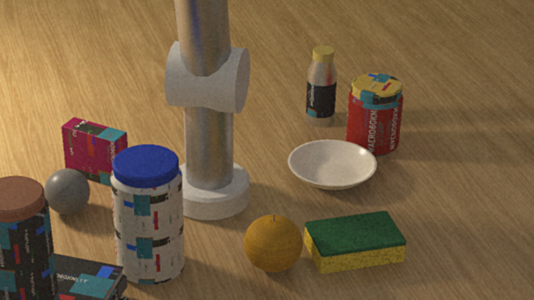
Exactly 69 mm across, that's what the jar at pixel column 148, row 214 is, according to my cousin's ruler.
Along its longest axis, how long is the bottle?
106 mm
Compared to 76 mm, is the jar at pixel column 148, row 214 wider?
no
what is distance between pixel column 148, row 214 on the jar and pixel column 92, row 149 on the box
224 mm
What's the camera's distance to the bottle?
1341 mm
